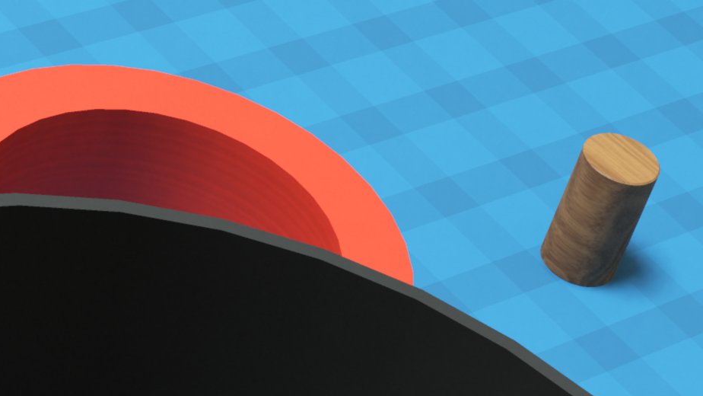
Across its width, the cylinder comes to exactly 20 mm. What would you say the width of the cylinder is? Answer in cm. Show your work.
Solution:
True size ~ 2.0 cm (as stated)
Answer: 2.0 cm
